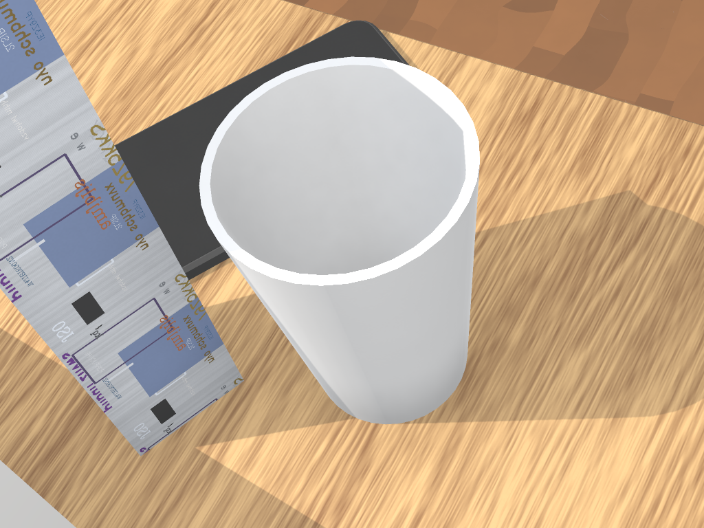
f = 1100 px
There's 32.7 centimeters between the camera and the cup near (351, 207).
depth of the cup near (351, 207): 32.7 centimeters
